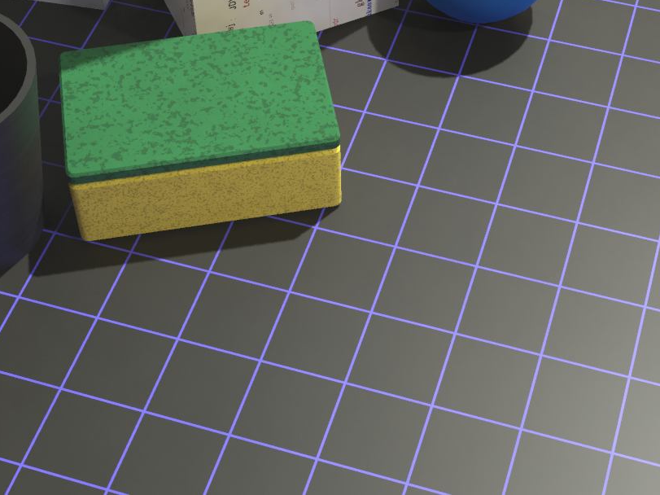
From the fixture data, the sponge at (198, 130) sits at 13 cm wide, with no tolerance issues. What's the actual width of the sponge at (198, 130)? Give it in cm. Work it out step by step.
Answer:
Real size = 13.0 cm, as given
Answer: 13.0 cm
